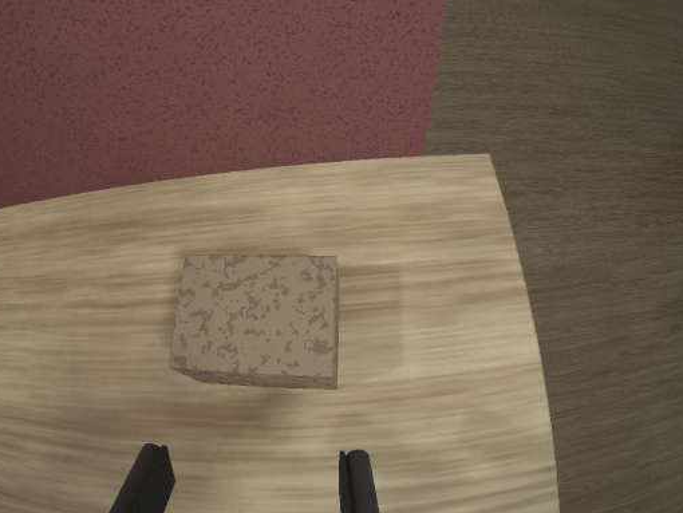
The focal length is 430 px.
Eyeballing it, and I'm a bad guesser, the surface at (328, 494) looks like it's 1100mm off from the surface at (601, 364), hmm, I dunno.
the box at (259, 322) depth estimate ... 192mm
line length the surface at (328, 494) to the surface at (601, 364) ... 1225mm
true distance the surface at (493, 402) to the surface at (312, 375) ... 106mm
